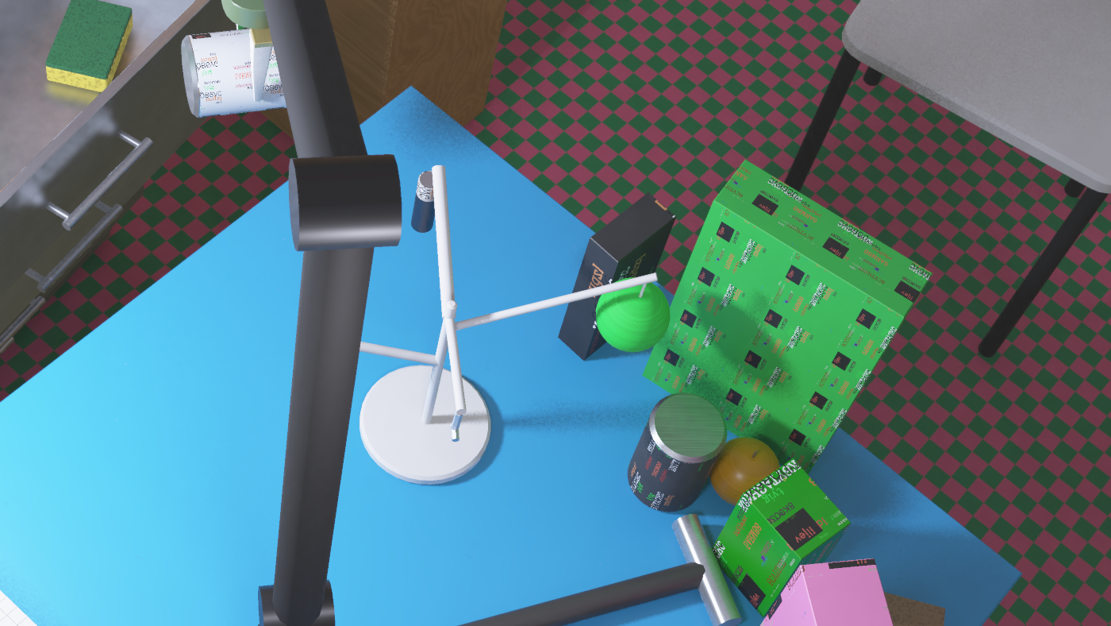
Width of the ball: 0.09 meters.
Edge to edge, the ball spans 0.09 meters.
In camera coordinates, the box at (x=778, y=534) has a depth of 2.28 meters.
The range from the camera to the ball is 2.25 meters.
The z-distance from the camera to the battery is 2.36 meters.
